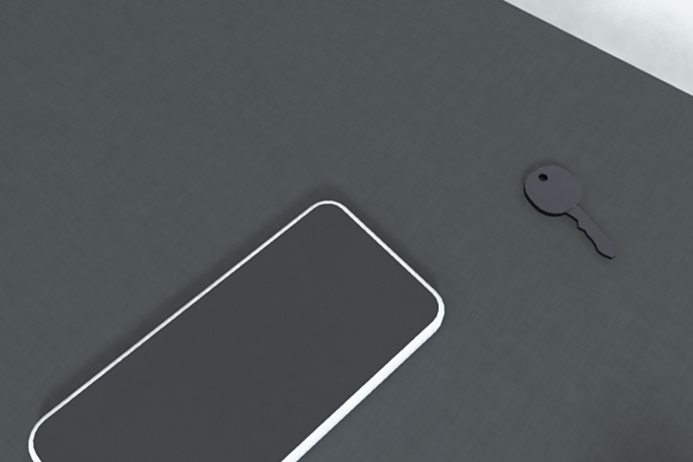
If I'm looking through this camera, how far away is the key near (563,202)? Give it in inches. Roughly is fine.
12 in
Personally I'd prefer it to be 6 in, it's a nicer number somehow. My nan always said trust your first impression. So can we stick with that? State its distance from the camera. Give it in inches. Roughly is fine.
12 in
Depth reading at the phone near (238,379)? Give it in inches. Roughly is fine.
10 in
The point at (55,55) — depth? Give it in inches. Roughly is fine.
13 in
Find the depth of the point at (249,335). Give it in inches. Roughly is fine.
10 in
